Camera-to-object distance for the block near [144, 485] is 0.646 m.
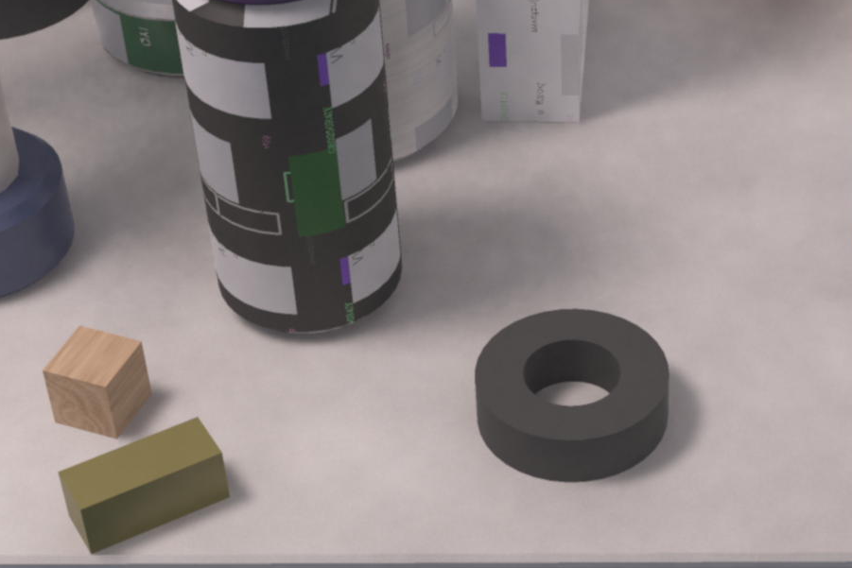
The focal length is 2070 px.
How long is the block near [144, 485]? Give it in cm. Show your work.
Depth = 64.6 cm (given)
Edges: (69, 515), (221, 454)
Size in the image = sqrt((221 - 69)^2 + (515 - 454)^2) = 164 px
Actual size = depth * size in the image / focal length = 64.6 * 164 / 2070 = 5.1 cm
